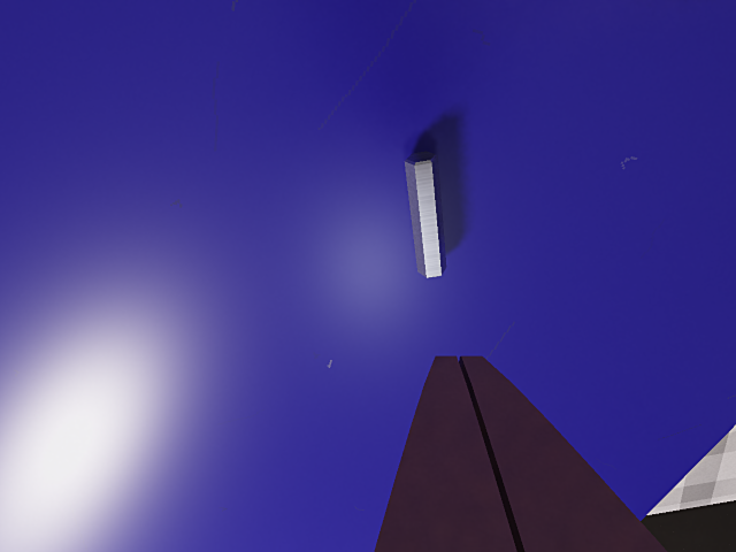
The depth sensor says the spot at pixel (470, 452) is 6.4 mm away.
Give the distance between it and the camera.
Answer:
I think there's been a mix-up: it looks like 6.4 cm, not 6.4 mm.
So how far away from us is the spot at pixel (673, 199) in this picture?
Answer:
Around 12.7 cm.
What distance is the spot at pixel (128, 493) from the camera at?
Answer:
Somewhere near 18.9 cm.
